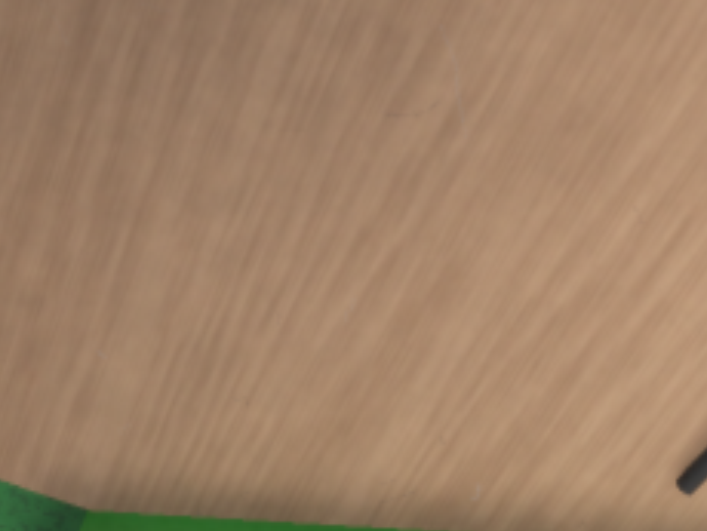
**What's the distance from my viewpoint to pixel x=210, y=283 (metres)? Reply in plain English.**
It's 0.209 m away.

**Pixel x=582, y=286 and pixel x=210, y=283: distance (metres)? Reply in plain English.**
About 0.066 m apart.

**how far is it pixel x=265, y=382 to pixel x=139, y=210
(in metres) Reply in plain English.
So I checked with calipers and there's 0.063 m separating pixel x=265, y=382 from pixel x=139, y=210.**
Straight line: 0.063 m.

